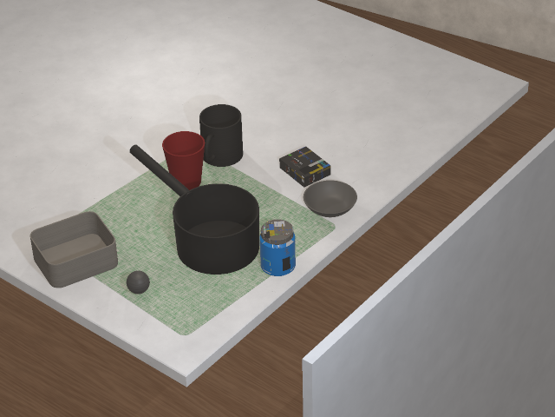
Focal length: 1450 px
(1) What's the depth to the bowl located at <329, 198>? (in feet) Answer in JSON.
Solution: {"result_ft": 9.9}
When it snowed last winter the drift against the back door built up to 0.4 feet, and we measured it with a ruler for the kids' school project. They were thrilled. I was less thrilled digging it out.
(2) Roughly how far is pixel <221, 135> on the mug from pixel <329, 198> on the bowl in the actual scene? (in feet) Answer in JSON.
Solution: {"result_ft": 0.9}
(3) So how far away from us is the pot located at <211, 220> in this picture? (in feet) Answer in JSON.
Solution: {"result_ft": 9.7}
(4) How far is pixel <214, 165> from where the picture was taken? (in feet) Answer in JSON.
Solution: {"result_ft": 10.2}
